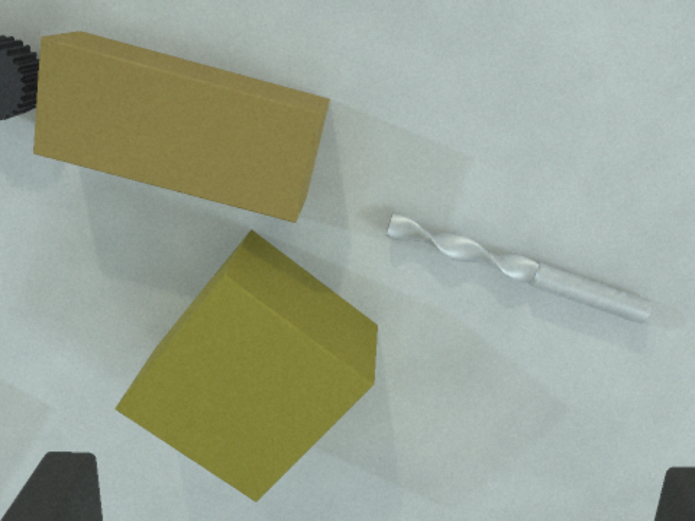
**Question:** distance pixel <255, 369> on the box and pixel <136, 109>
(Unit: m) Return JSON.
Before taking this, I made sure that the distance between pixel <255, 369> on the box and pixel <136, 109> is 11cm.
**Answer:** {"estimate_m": 0.11}

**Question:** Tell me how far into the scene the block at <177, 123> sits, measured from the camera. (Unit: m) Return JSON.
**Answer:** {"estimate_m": 0.251}

